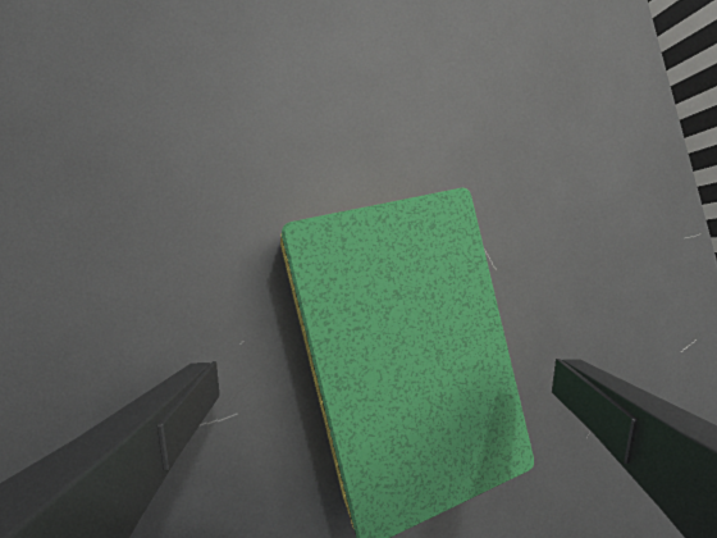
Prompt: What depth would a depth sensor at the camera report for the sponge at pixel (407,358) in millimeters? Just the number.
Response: 118

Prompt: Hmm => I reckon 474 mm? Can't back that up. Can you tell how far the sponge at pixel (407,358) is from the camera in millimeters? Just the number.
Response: 118

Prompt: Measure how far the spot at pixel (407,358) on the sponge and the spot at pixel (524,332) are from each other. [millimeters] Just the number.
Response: 79

